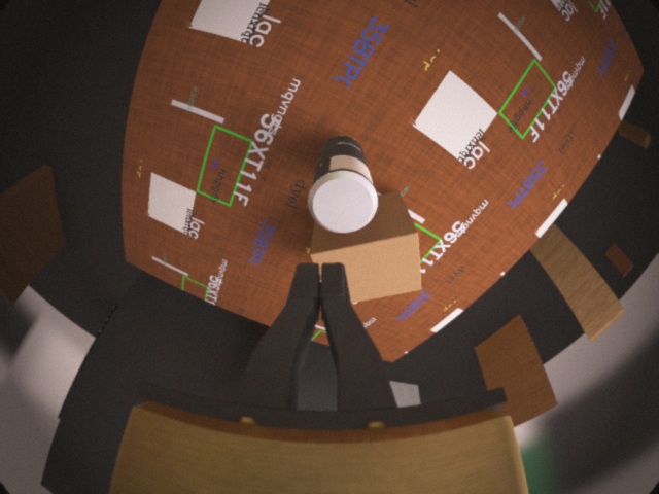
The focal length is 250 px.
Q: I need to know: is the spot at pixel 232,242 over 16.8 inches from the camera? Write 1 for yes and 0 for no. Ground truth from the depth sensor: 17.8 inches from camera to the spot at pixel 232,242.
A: 1
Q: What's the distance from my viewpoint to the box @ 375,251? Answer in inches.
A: 11.9
